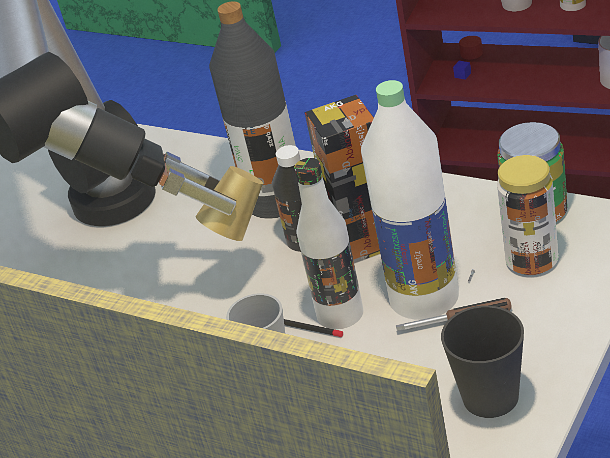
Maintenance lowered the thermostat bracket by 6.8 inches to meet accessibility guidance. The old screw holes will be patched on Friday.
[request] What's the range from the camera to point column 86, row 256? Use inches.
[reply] 71.3 inches or so.
